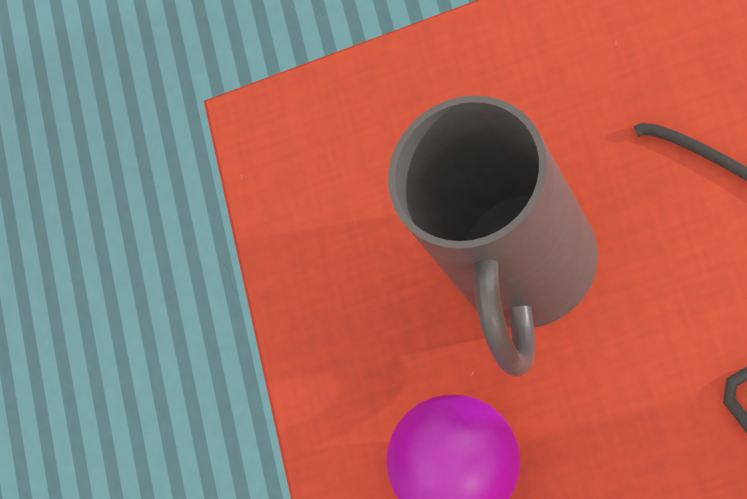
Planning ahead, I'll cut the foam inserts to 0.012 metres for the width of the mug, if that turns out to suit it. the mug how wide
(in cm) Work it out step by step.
Depth ≈ 72.8 cm
Opposite edges: (439, 266), (565, 181)
Size in pixels = √((565 − 439)² + (266 − 181)²) = 152 px
Focal length ≈ 1780 px
Real size = depth × size in pixels / focal length = 72.8 × 152 / 1780 = 6.2 cm
